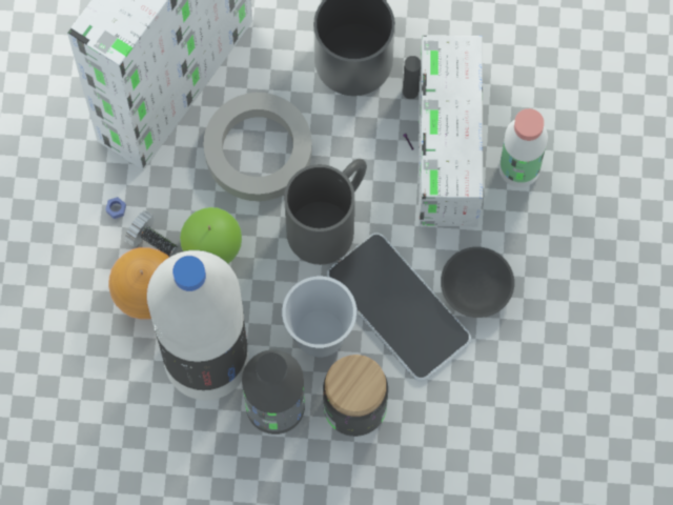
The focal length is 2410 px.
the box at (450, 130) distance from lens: 2.47 m
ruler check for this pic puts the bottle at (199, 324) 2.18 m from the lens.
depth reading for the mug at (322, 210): 2.46 m
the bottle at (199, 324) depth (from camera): 2.18 m
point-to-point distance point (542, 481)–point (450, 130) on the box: 0.36 m
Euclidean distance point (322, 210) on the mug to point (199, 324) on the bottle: 0.32 m
